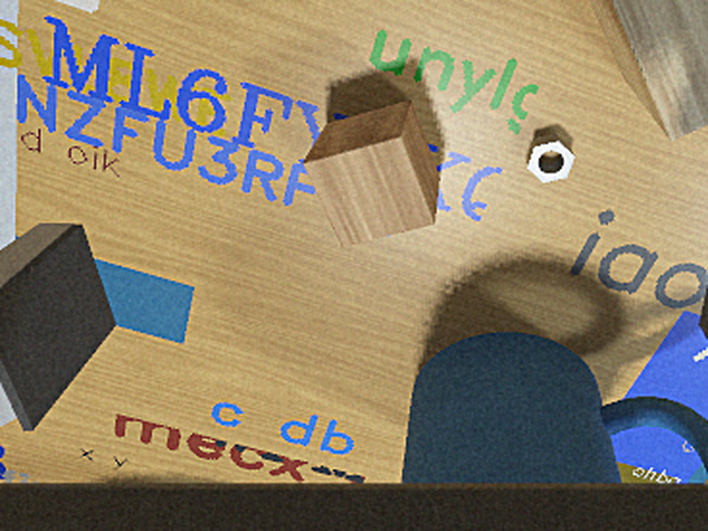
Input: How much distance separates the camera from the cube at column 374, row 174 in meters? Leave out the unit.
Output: 0.16
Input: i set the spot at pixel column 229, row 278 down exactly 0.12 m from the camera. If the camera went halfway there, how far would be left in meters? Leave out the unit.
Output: 0.06
